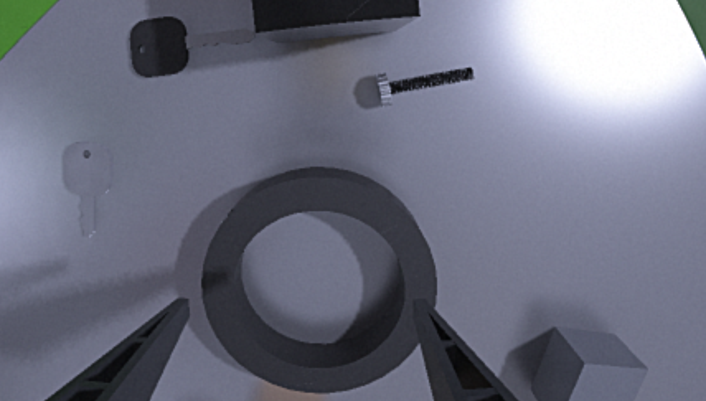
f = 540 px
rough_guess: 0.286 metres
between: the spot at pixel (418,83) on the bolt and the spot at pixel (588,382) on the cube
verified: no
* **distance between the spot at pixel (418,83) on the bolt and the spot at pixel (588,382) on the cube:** 0.162 metres.
